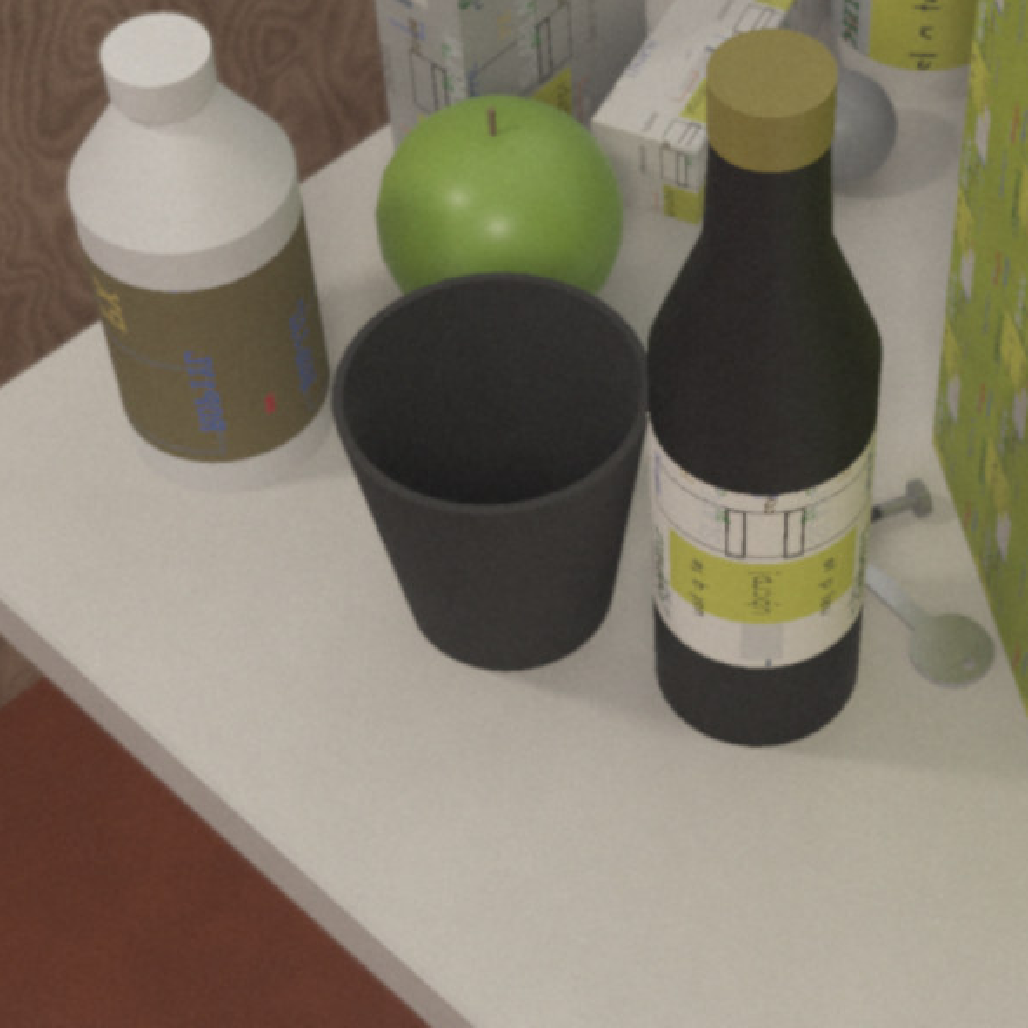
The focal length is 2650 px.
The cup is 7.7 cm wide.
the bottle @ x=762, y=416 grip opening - 5.8 cm
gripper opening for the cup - 7.7 cm
